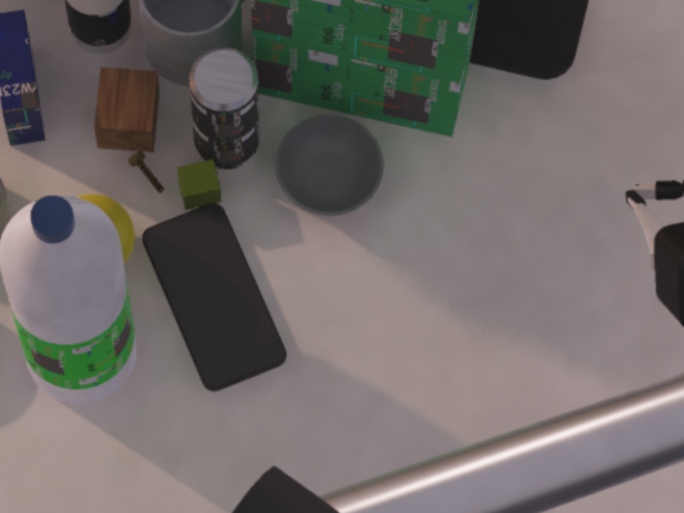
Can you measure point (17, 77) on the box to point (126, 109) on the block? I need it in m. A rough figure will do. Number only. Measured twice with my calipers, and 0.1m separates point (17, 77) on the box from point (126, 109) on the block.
0.1
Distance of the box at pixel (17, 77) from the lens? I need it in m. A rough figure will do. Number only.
2.5
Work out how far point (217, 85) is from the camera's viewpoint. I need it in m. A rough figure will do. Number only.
2.4
